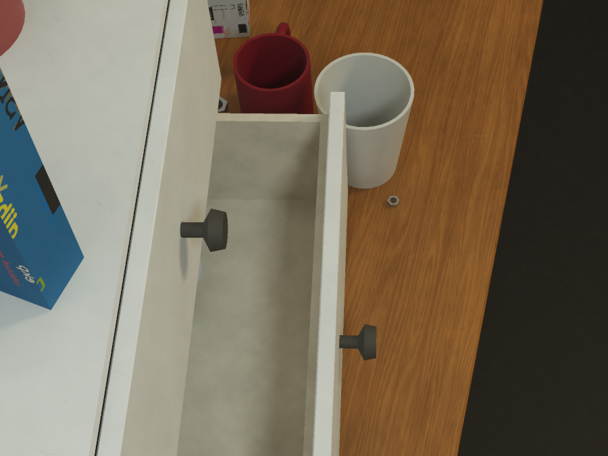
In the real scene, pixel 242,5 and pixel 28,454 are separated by 63 cm, point to point.
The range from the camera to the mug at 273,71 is 101.8 cm.
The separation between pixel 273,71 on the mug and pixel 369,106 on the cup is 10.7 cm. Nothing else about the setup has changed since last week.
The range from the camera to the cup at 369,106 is 97.3 cm.
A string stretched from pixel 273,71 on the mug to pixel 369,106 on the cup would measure 10.7 cm.
